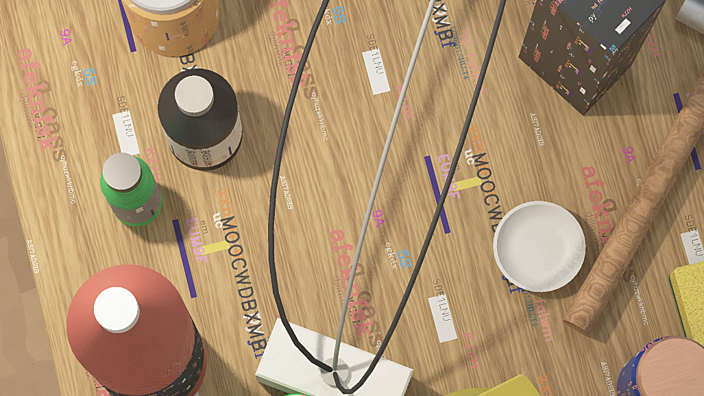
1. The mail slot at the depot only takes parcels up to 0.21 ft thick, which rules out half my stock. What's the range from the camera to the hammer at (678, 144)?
About 5.8 ft.
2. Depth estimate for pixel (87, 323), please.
About 4.9 ft.
